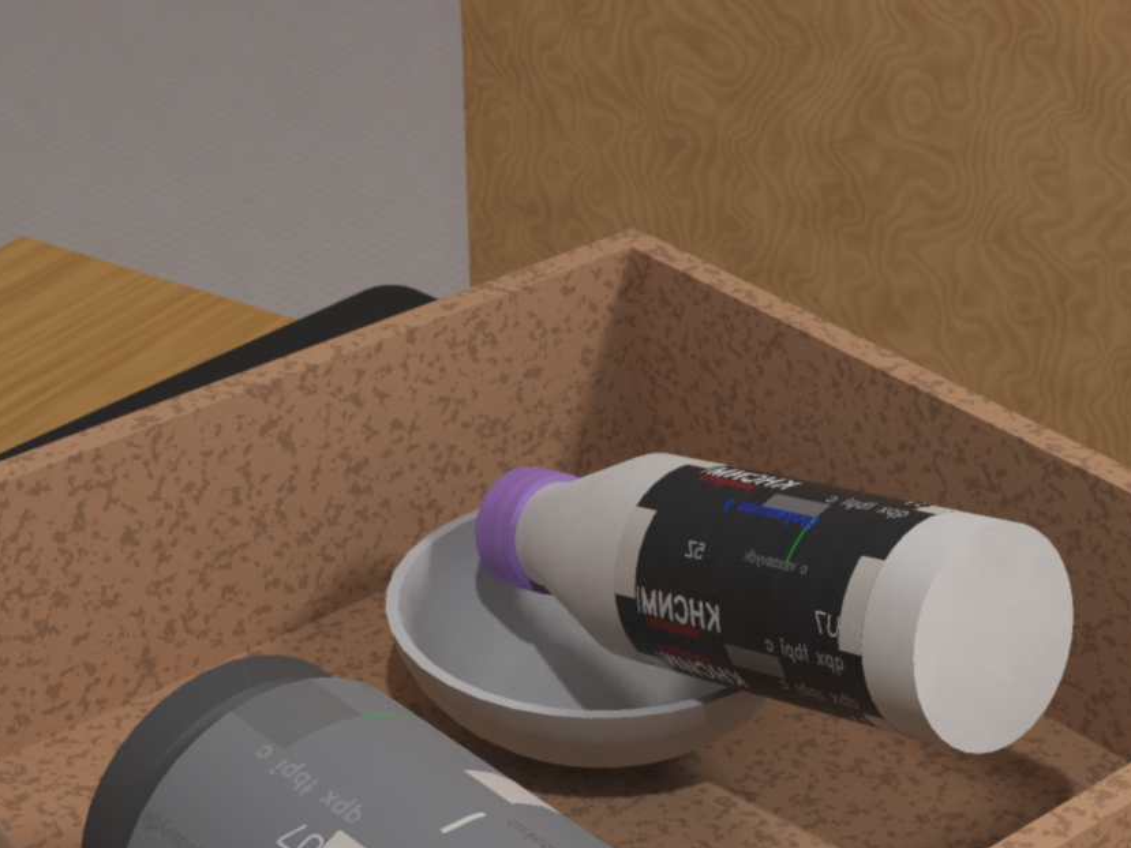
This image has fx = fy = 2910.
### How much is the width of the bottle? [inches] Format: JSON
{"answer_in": 1.9}

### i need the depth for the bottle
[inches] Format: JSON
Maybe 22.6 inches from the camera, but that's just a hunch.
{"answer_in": 24.2}

